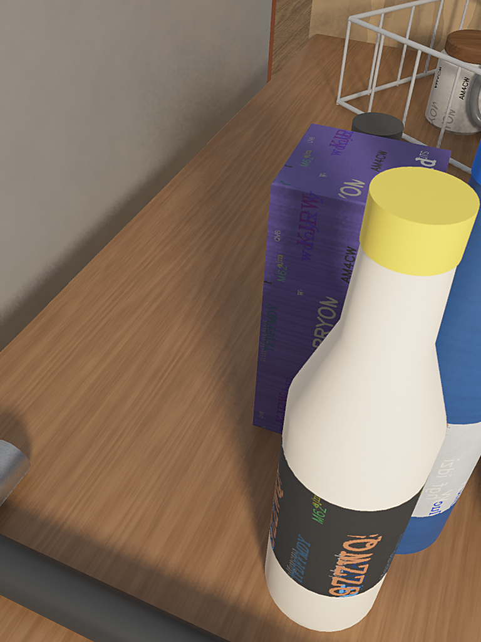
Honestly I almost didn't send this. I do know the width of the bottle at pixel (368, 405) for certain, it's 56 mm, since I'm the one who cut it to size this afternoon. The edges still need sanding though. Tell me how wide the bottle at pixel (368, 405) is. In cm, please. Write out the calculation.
Actual size = 5.6 cm (from the question)
Answer: 5.6 cm
